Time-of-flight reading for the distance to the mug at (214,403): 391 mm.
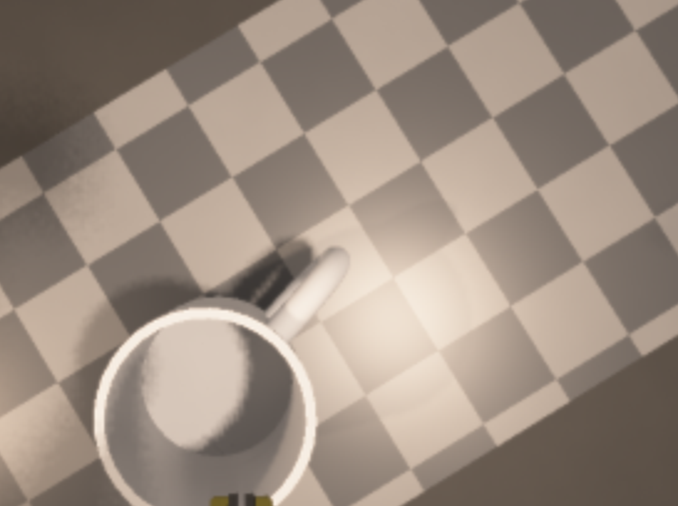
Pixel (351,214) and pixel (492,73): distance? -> ~105 mm.
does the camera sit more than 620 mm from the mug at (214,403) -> No.
